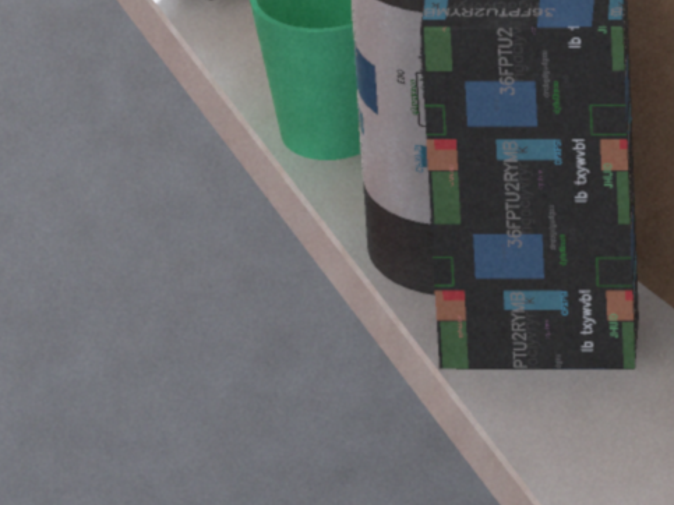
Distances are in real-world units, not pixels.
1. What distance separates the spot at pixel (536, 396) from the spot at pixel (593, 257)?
Roughly 0.2 ft.
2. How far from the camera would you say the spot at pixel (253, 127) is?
Roughly 10.7 ft.
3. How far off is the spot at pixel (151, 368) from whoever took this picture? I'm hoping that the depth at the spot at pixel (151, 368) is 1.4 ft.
Roughly 13.3 ft.
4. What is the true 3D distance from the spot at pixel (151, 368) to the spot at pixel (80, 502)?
Roughly 0.3 ft.
